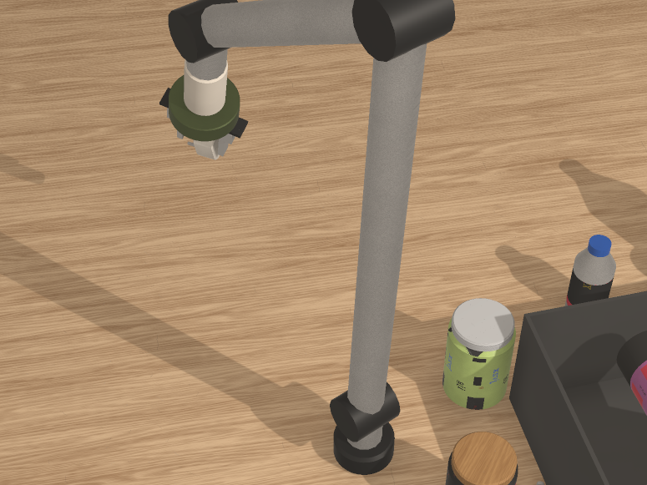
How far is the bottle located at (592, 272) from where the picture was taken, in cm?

approx. 151.9 centimeters

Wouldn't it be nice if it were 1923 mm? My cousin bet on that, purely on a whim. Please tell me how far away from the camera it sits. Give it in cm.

approx. 151.9 centimeters

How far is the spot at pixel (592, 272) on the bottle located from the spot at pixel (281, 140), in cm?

approx. 59.3 centimeters

